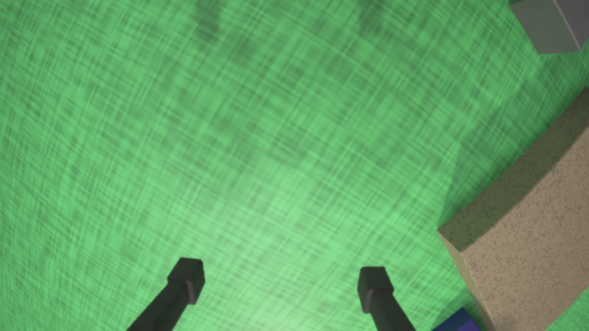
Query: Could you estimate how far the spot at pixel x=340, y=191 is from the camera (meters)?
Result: 0.159 m
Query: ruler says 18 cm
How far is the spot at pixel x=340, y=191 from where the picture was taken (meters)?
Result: 0.18 m
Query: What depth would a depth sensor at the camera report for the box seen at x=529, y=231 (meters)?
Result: 0.155 m
